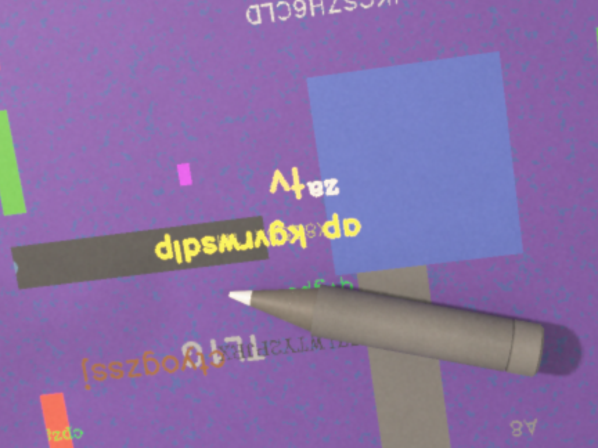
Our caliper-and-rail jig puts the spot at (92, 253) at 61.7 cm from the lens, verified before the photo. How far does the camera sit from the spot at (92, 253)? 61.7 cm
